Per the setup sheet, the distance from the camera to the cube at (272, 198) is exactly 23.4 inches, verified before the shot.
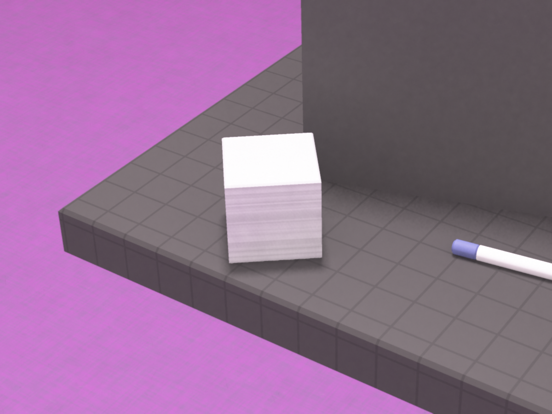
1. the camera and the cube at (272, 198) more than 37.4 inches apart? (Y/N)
N
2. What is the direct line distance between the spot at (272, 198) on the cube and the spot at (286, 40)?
76.2 inches
